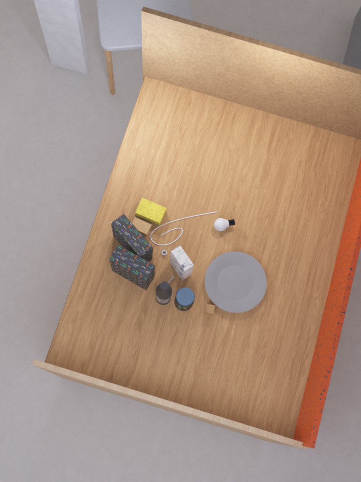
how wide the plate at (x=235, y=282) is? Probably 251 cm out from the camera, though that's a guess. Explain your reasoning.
Depth ≈ 250.9 cm
Edge pixels: (207, 268), (263, 296)
Apparent size = √((263 − 207)² + (296 − 268)²) = 63 px
Focal length ≈ 650 px
True size = depth × apparent size ÷ focal length = 250.9 × 63 ÷ 650 = 24.3 cm
